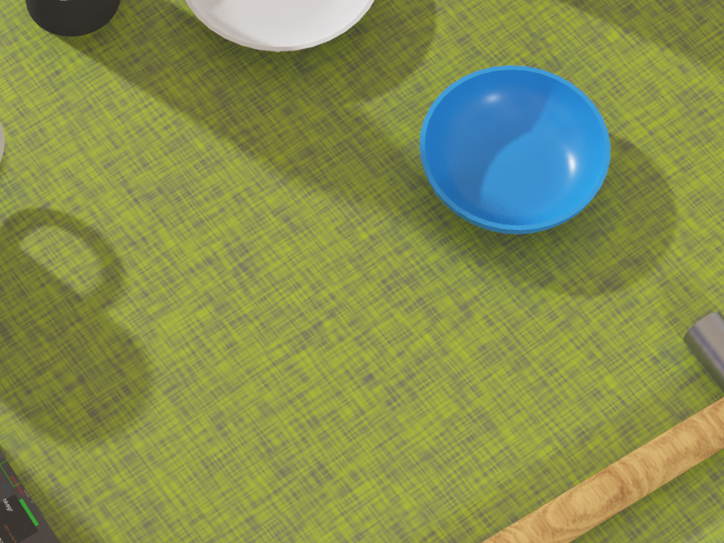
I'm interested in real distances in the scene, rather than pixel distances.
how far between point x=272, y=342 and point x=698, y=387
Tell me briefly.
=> My estimate is 0.25 m.
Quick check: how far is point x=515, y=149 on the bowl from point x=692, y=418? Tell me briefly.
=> The distance is about 0.21 m.
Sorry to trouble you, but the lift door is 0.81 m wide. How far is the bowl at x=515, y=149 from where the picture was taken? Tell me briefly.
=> Looks like 1.34 m.
